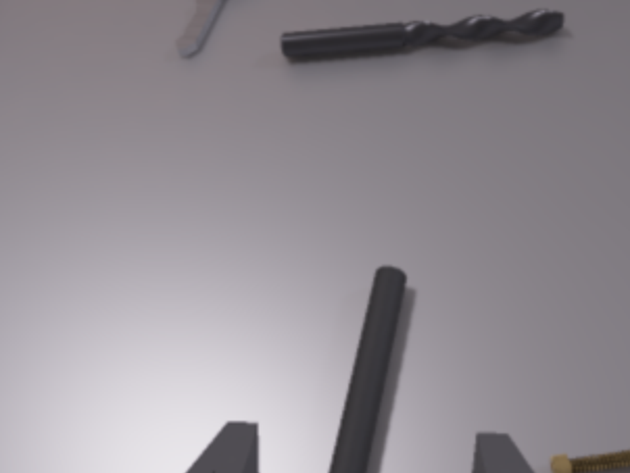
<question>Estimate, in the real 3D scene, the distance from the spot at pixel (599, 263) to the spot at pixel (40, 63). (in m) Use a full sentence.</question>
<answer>From the spot at pixel (599, 263) to the spot at pixel (40, 63) it is 0.159 m.</answer>
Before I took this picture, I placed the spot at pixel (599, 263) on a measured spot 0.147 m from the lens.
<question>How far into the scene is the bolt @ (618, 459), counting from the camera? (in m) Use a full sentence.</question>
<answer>Seen from the camera, the bolt @ (618, 459) lies at a depth of 0.119 m.</answer>
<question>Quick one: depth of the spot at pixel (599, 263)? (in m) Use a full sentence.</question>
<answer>The depth of the spot at pixel (599, 263) is 0.147 m.</answer>
